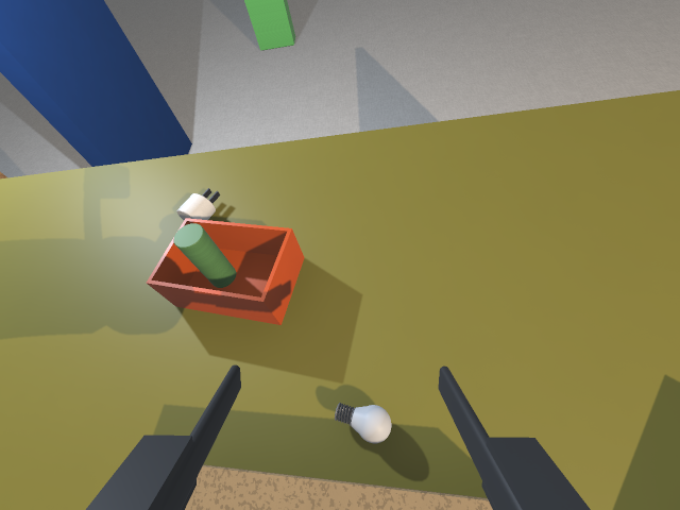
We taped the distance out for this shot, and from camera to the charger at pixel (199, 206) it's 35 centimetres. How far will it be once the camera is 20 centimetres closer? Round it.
15 centimetres

